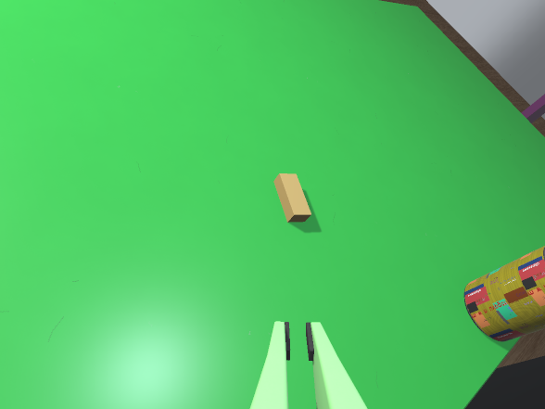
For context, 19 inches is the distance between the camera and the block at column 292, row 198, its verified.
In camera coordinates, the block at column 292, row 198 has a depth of 19 inches.
